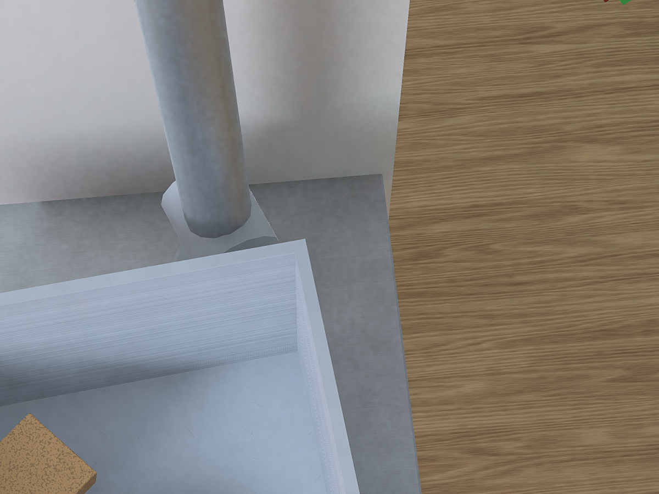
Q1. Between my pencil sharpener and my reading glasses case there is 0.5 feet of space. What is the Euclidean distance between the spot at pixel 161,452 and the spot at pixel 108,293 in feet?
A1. 0.7

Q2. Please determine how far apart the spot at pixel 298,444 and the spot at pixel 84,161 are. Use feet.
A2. 1

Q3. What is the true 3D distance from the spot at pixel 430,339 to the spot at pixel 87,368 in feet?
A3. 3.7

